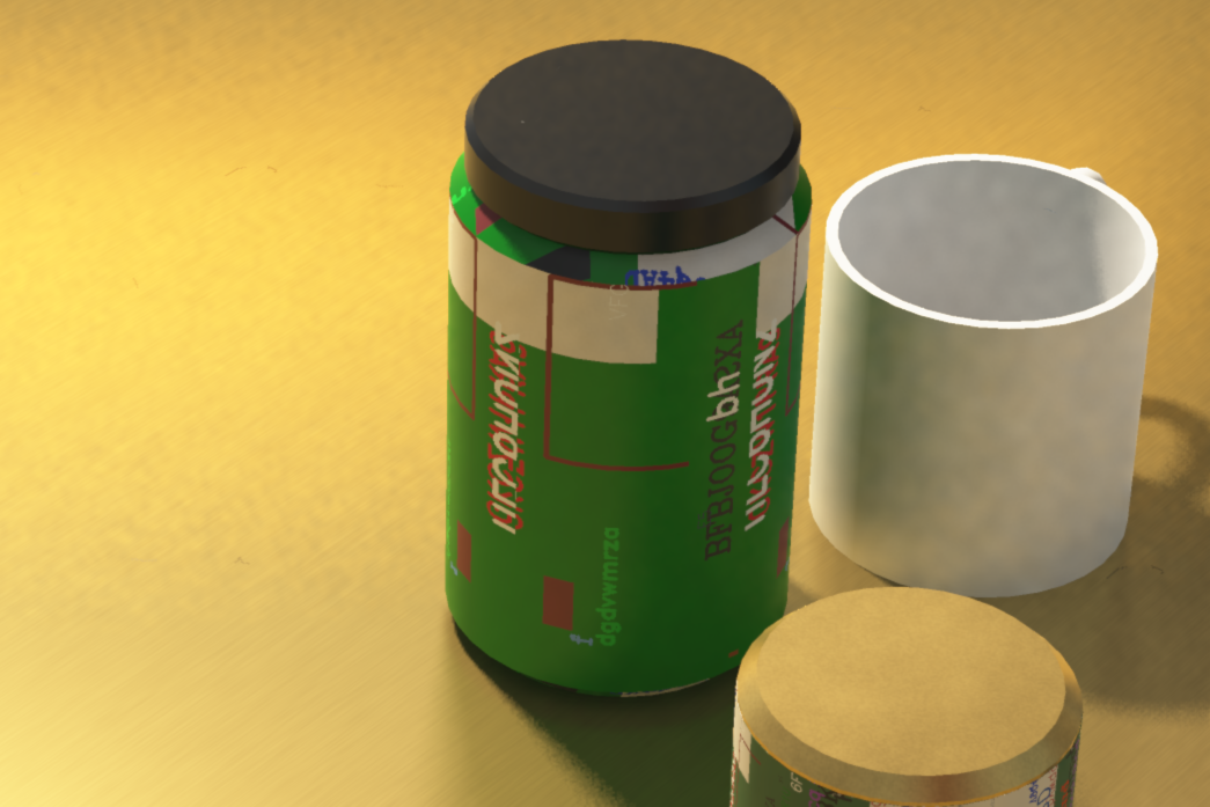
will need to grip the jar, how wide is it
8.7cm
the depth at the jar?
104cm
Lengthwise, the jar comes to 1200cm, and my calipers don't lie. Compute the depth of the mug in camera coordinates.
110.7cm
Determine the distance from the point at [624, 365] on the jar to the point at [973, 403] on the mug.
11.3cm
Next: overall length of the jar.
It looks closer to 16.5cm, so I'd double-check that 1200cm.
